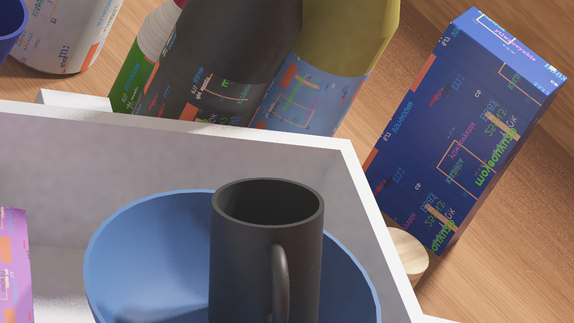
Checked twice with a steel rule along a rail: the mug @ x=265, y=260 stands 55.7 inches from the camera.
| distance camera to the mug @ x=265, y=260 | 55.7 inches |
